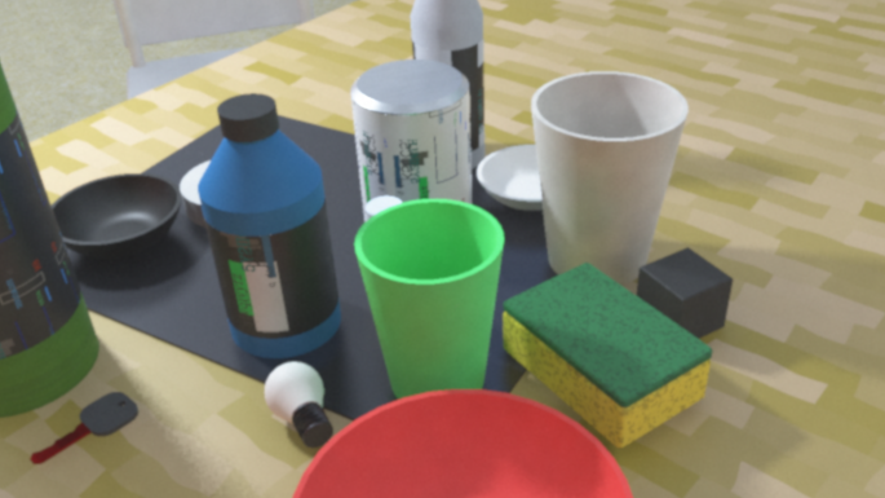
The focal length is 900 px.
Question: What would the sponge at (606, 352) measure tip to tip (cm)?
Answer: 10.3 cm

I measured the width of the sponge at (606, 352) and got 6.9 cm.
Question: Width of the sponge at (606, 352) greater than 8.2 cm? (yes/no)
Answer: No

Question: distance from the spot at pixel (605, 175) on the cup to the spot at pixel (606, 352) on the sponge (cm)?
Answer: 10.3 cm

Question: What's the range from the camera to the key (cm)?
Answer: 47.9 cm

